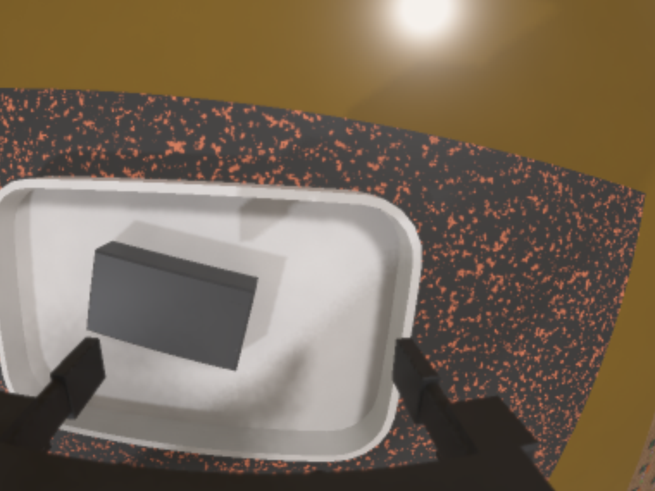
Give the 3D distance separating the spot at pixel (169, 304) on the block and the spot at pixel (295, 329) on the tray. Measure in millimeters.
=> 66
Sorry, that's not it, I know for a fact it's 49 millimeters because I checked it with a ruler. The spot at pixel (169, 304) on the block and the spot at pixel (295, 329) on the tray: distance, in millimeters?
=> 49
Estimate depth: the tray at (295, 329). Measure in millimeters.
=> 157
